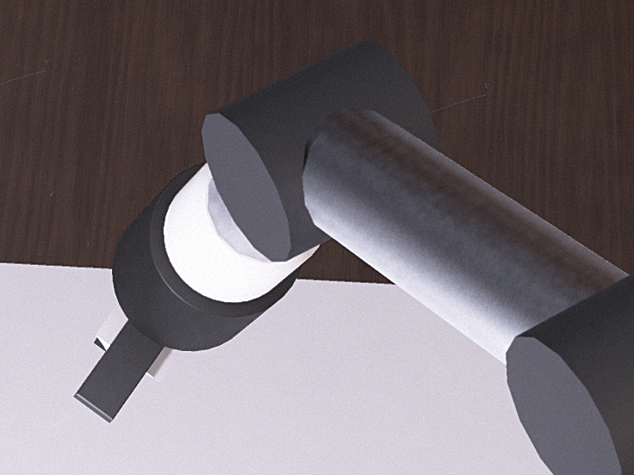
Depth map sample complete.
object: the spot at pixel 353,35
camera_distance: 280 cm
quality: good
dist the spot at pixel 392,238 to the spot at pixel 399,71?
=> 9 cm
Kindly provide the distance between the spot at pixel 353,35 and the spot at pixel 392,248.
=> 184.5 cm
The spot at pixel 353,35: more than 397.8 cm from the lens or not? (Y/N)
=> N
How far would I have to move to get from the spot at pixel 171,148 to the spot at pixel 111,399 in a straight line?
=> 152.9 cm
